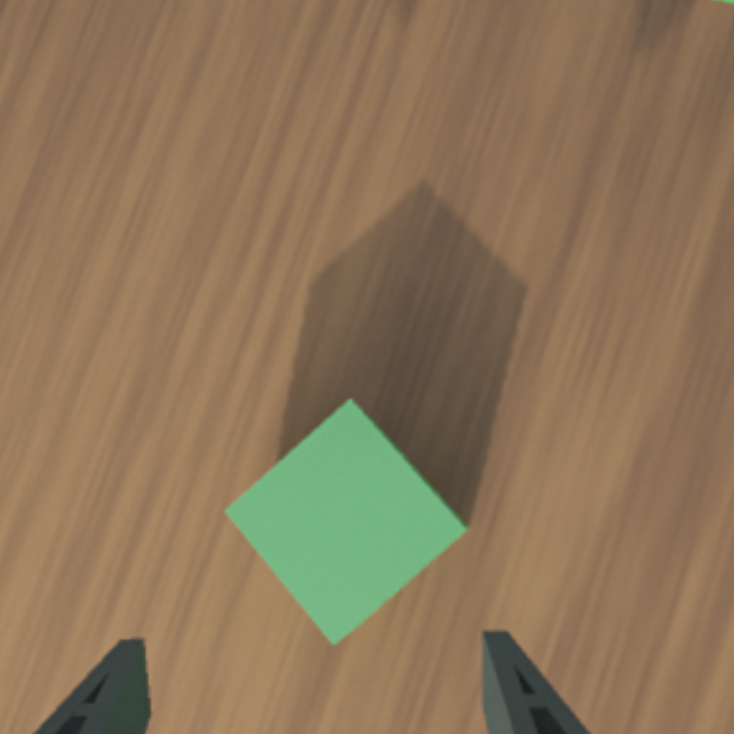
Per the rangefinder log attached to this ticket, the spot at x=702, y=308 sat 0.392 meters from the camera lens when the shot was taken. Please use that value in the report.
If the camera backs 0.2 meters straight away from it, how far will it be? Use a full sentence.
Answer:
Going by the figure you gave, it's 0.592 meters.
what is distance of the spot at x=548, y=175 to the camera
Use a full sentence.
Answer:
The camera is separated from the spot at x=548, y=175 by 0.411 meters.
